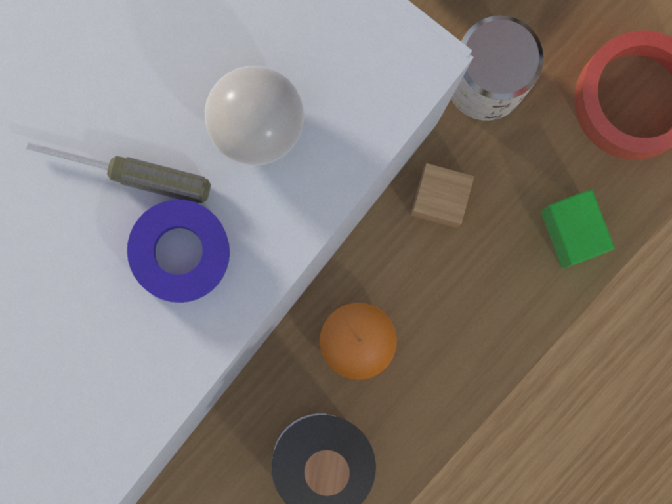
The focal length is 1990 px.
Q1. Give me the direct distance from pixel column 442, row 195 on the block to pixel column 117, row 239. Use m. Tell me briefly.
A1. Looks like 0.4 m.

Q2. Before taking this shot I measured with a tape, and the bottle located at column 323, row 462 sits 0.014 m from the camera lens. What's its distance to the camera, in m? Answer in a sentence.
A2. About 1.3 m, going by the photo. Is 0.014 m a typo?

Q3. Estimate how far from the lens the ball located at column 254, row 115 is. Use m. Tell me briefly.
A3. That's 1.3 m.

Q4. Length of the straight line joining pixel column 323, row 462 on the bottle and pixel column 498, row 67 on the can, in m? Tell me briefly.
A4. Around 0.4 m, point to point.

